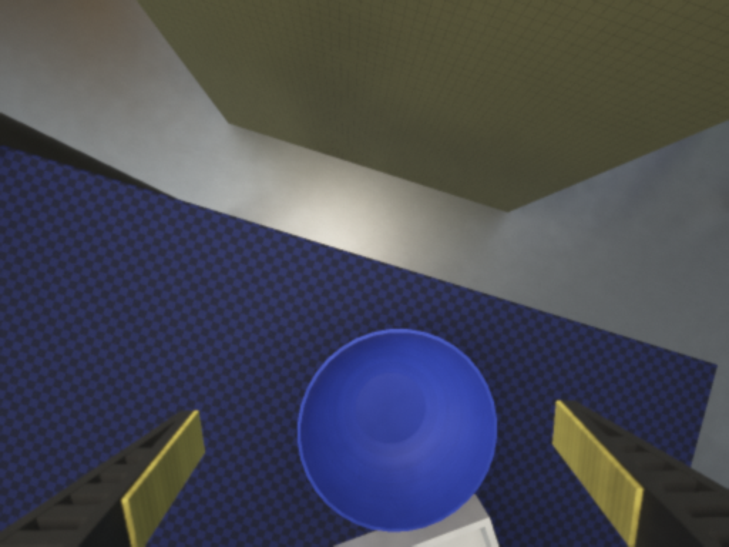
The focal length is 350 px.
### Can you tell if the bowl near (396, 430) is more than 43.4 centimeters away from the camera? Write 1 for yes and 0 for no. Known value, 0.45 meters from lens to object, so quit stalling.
1

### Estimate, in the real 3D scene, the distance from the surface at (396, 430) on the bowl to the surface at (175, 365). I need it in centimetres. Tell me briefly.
29 centimeters

